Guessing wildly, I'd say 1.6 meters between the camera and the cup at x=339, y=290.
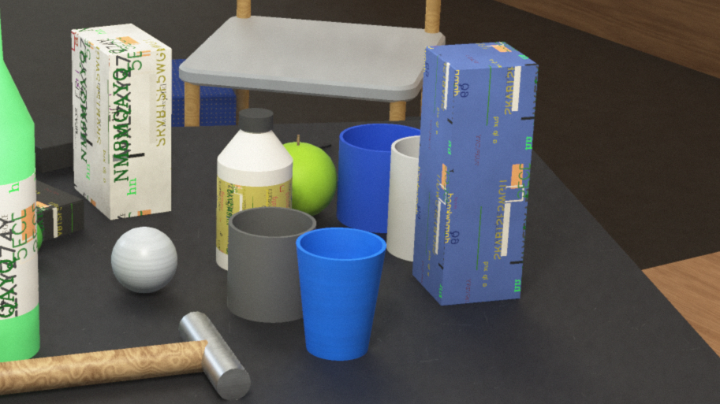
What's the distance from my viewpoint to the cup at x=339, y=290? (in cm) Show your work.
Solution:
True size ≈ 5.9 cm
Edges: (301, 294), (377, 294)
Size in pixels = 377 - 301 = 76 px
Focal length ≈ 1840 px
Depth = focal length · true size / size in pixels = 1840 · 5.9 / 76 = 142.8 cm
